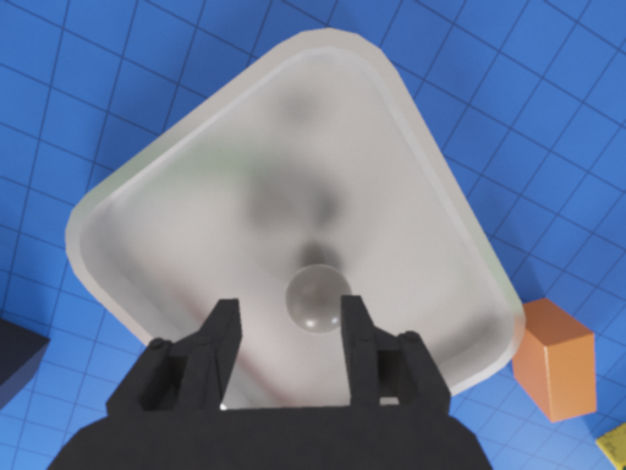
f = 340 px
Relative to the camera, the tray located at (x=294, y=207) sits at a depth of 19.9 cm.
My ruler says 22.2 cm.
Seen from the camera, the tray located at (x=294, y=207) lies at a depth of 22.2 cm.
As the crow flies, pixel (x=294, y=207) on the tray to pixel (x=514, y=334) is 17.3 cm.
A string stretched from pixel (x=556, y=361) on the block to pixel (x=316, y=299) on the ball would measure 16.3 cm.
